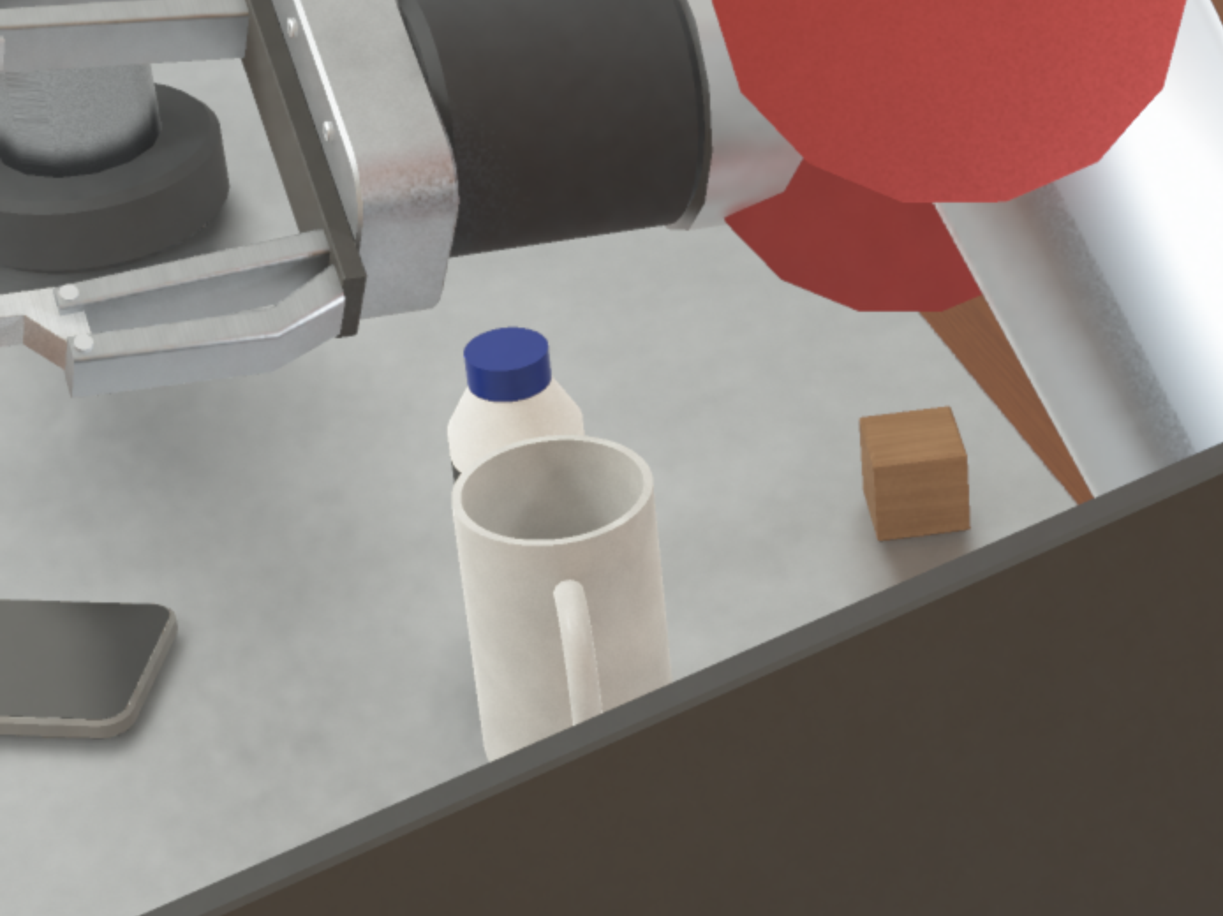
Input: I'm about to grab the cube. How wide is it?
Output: roughly 3.9 cm
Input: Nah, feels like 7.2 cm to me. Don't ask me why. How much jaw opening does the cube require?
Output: Approximately 3.9 cm.
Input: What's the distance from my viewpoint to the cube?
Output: Roughly 133.1 cm from the viewpoint.
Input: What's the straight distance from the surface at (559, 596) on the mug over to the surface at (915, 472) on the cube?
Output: Somewhere around 20.1 cm.
